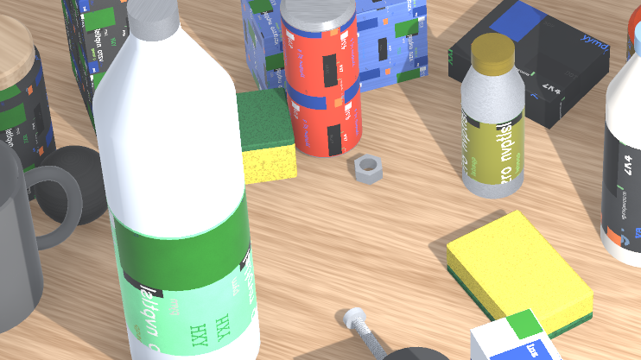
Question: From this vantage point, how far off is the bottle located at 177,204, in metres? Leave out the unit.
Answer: 1.5

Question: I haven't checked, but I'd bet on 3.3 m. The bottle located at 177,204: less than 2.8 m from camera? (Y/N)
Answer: Y.

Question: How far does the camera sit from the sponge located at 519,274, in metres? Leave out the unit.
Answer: 1.7

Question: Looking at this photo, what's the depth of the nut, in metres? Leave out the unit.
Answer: 1.8

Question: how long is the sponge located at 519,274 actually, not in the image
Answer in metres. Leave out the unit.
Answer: 0.1

